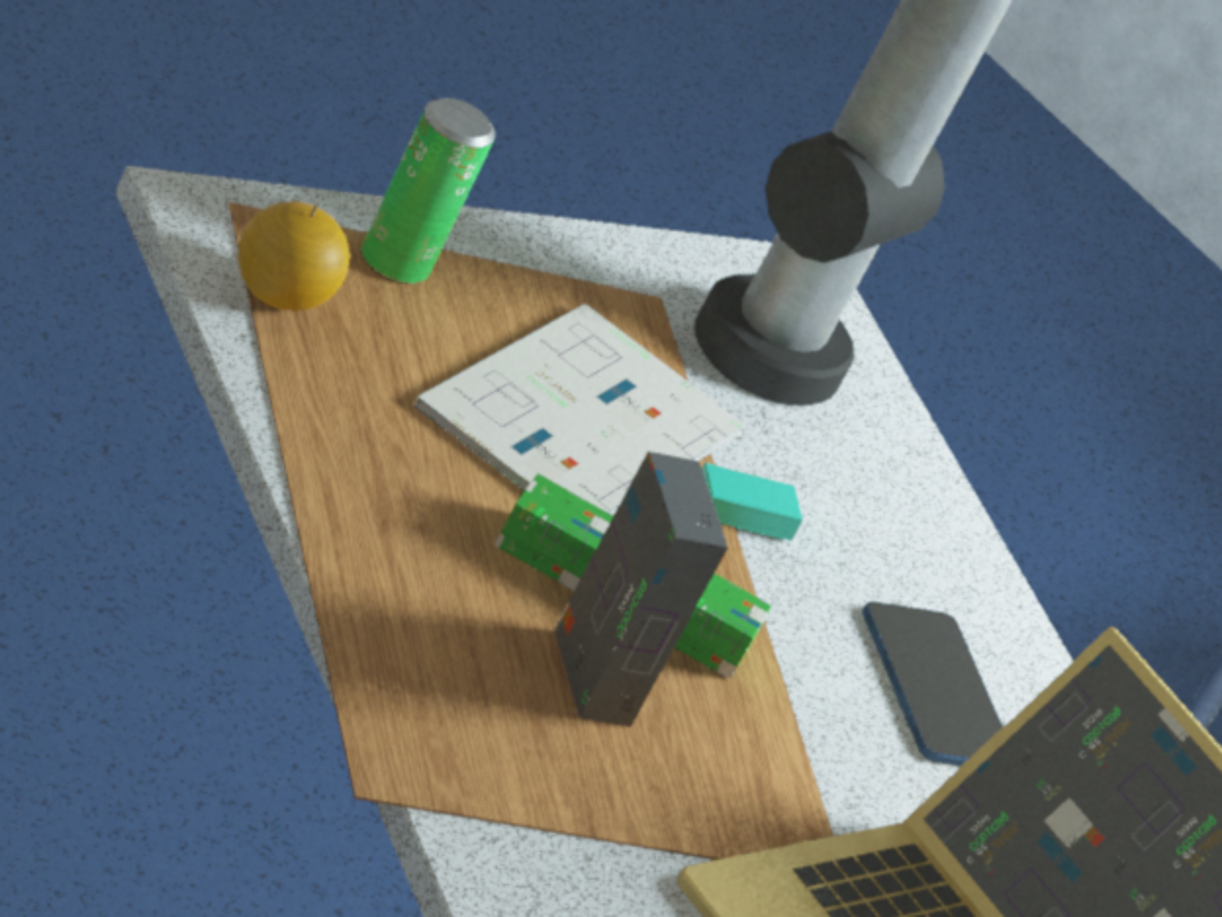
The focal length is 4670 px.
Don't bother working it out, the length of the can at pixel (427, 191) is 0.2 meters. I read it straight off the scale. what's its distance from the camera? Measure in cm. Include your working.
Physical size ≈ 20.0 cm (from the question)
Edge pixels: (385, 278), (468, 105)
Size in the image = √((468 − 385)² + (278 − 105)²) = 192 px
Distance from the camera = focal length × physical size ÷ size in the image = 4670 × 20.0 ÷ 192 = 486.5 cm
